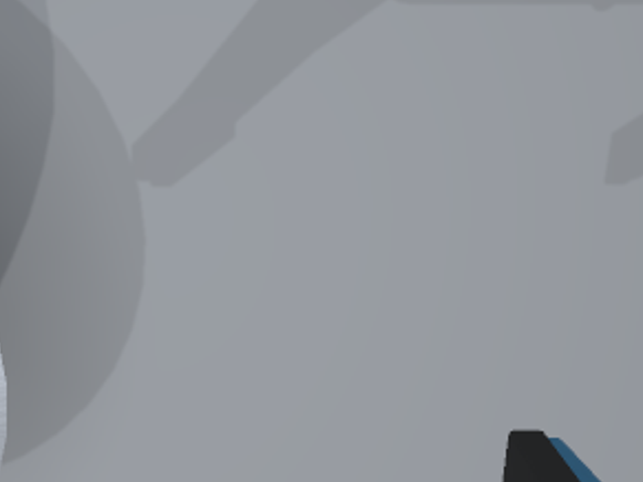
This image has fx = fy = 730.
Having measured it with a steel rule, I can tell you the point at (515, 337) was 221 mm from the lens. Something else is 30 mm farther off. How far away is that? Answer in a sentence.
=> That comes to 251 mm.
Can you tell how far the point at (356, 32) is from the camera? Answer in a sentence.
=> The point at (356, 32) has a depth from the camera of 192 mm.
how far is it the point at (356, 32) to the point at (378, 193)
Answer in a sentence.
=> The vector from the point at (356, 32) to the point at (378, 193) has a length of 43 mm.
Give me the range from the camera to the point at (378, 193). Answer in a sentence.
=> The point at (378, 193) sits 204 mm from the camera.
